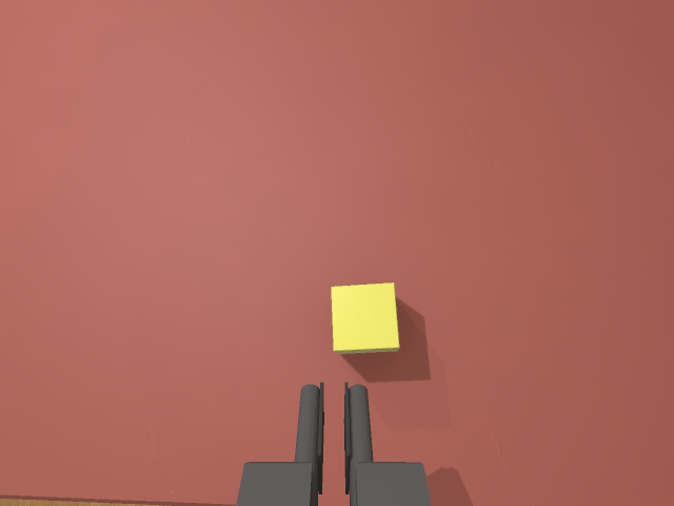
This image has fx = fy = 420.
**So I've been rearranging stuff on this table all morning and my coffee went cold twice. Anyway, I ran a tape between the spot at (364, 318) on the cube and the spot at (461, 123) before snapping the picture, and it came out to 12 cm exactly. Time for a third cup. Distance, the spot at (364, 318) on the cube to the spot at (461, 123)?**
12 cm

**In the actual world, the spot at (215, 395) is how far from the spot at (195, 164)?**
about 12.2 cm

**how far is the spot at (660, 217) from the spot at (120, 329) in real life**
about 26.5 cm

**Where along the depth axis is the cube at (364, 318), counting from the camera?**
about 17.1 cm

